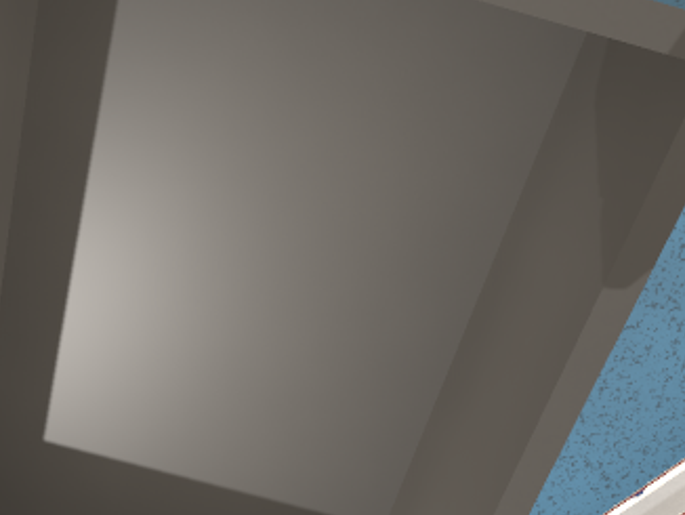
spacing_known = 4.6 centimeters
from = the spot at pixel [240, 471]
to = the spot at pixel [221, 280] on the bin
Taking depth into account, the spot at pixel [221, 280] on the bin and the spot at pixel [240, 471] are 4.6 centimeters apart.
